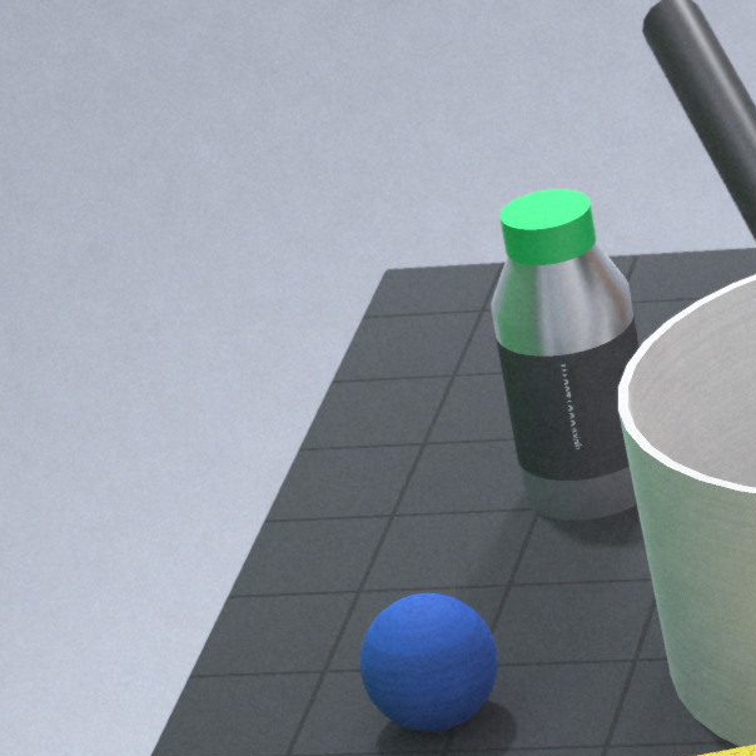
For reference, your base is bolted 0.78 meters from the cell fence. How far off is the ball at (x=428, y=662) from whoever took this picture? ~1.45 meters.
